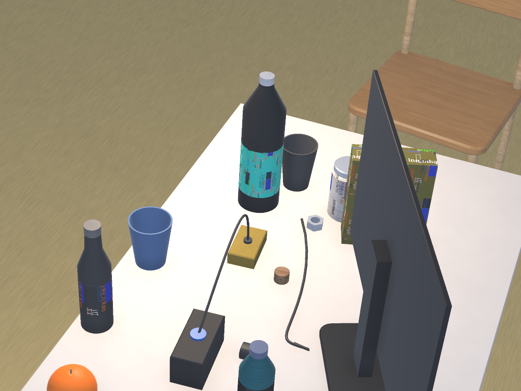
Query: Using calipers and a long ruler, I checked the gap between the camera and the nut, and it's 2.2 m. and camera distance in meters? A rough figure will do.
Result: 2.2 m
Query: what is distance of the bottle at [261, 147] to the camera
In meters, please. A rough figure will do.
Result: 2.1 m
